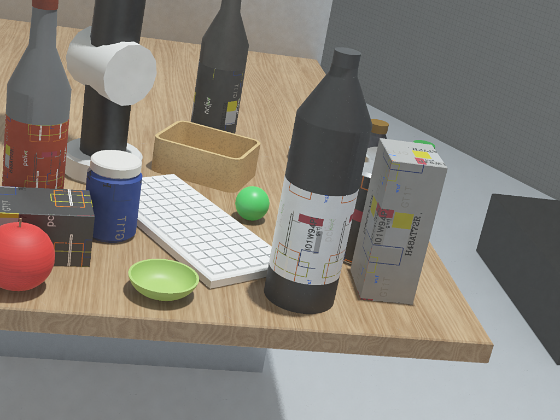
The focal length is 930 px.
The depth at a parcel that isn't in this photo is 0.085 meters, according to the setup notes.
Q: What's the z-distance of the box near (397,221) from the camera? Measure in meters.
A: 1.125
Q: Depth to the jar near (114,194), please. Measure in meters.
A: 1.16
